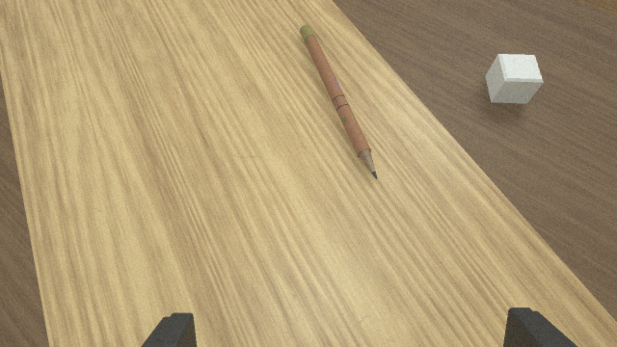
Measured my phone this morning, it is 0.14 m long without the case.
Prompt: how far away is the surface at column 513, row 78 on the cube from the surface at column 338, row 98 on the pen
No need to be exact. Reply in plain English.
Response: Looks like 0.11 m.

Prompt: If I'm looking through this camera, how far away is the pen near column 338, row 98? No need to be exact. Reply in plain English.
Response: 0.24 m, roughly.

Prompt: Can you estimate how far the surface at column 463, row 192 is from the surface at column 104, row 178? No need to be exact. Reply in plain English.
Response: Close to 0.21 m.

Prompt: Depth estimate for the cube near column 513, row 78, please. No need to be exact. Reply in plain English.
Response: That's 0.22 m.

